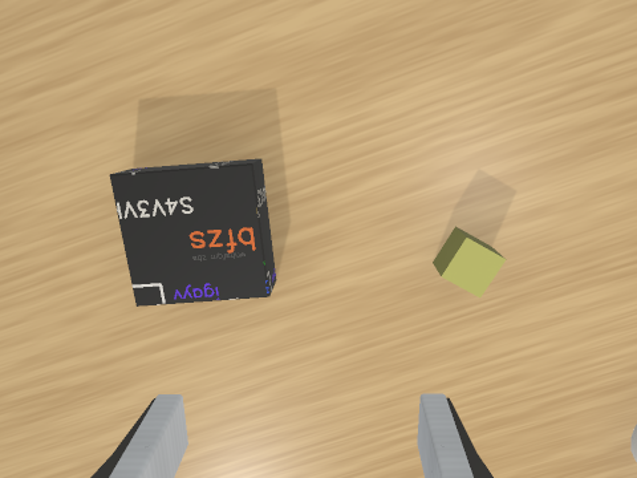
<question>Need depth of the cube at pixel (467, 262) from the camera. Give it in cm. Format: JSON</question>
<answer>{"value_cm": 21.9}</answer>
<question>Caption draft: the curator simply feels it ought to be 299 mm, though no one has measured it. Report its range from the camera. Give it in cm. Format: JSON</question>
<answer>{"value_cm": 21.9}</answer>
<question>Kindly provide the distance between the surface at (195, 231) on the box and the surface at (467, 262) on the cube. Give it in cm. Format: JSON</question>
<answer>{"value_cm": 12.8}</answer>
